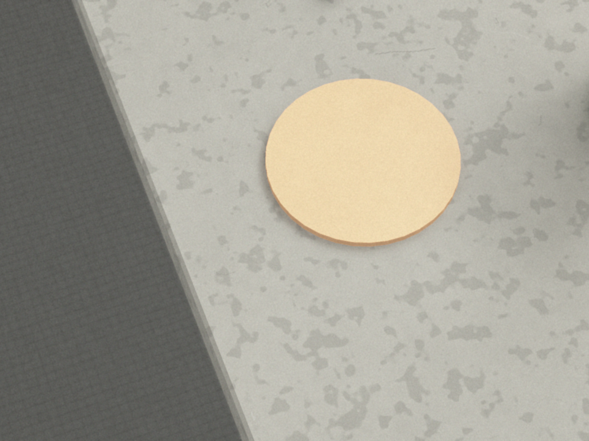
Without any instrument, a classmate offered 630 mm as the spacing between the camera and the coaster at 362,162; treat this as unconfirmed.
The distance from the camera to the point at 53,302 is 1773 mm.
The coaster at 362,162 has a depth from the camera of 792 mm.
